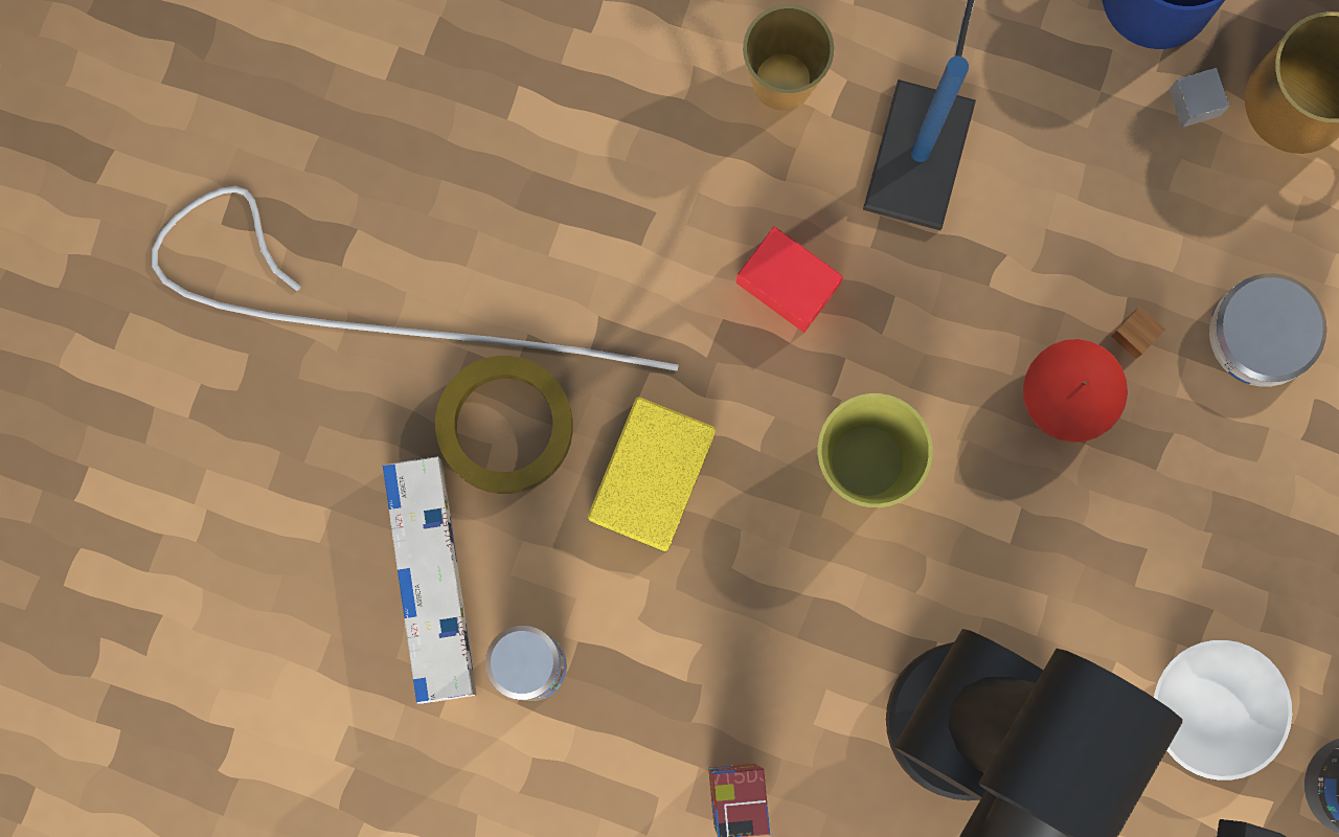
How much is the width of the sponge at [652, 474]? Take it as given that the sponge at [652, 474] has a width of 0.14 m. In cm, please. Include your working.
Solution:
True size = 14.0 cm (as stated)
There's nothing to calculate: the width is 14.0 cm.
